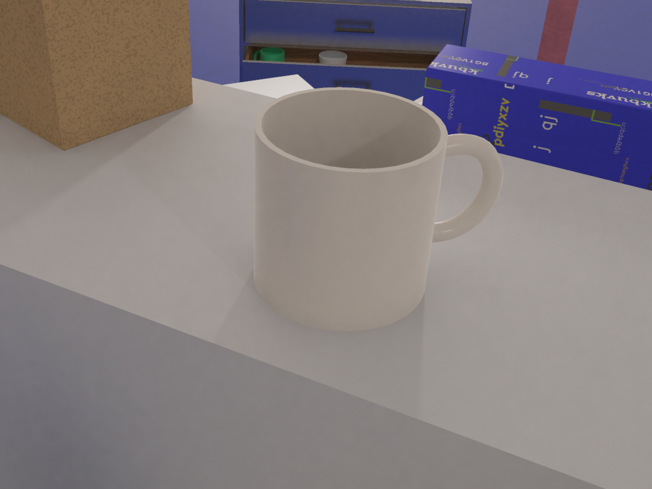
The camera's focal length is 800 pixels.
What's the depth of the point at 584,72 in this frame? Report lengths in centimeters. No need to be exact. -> The point at 584,72 sits about 58 cm away.
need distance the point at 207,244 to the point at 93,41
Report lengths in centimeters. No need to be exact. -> Around 15 cm, point to point.
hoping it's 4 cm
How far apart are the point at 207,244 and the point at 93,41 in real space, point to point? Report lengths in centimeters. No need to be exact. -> Roughly 15 cm.
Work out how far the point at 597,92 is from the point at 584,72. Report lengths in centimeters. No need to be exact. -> Around 4 cm, point to point.
